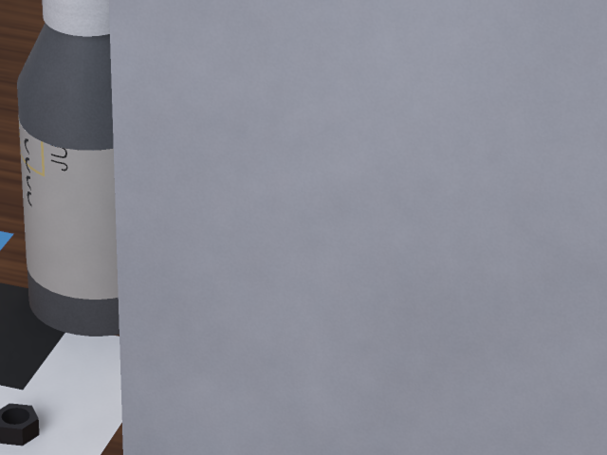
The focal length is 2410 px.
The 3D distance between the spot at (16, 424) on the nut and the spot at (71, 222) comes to 6.9 cm.
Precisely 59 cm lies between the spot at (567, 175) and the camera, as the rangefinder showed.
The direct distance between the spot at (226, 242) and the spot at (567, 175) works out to 10.1 cm.
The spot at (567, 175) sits 59 cm from the camera.
